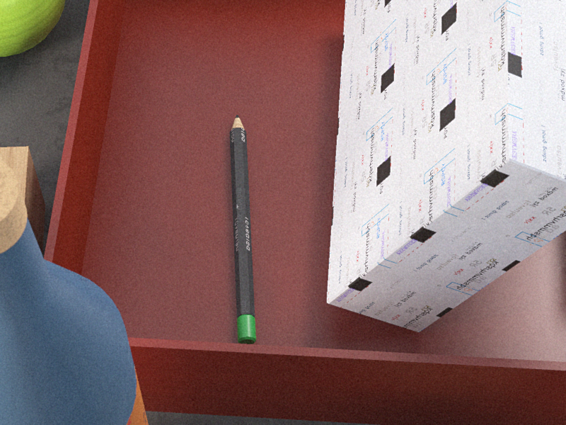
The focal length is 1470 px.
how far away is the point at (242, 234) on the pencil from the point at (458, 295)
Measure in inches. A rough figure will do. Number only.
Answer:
5
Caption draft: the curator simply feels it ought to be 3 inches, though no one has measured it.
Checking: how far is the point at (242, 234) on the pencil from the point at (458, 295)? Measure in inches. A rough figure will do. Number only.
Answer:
5
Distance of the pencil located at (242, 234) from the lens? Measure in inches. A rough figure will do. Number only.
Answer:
32
